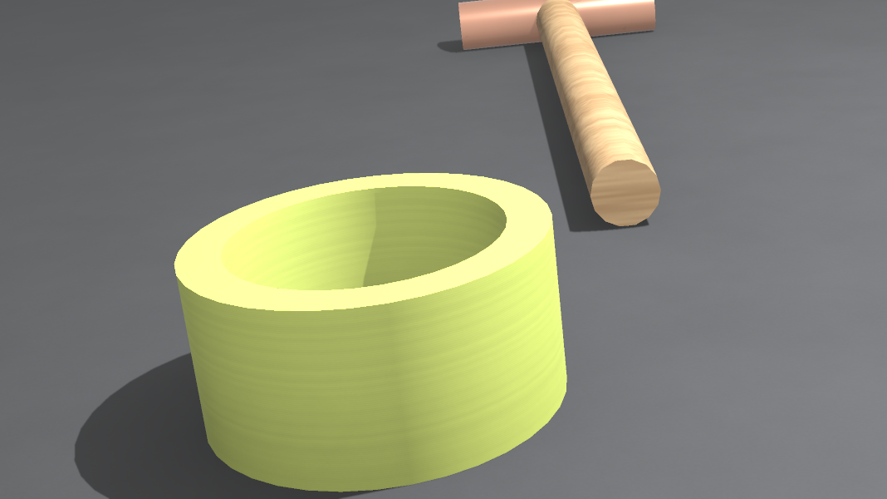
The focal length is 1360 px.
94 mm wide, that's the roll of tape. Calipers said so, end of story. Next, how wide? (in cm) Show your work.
Actual size = 9.4 cm (your figure)
No estimate is needed, so the answer is 9.4 cm.
